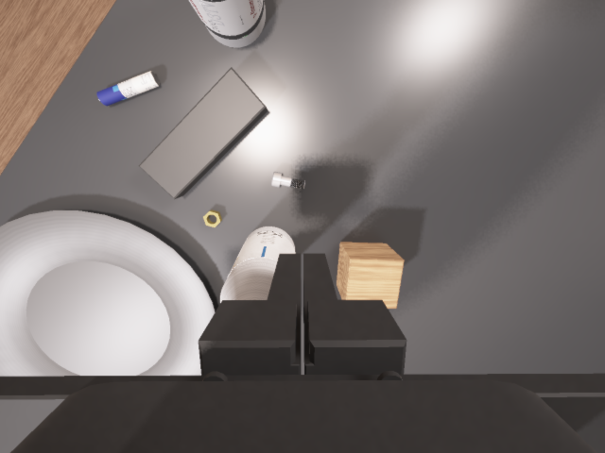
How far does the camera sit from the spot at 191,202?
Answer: 0.232 m.
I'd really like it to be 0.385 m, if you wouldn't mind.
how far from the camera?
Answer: 0.232 m.
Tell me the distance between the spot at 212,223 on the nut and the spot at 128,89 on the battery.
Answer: 0.116 m.
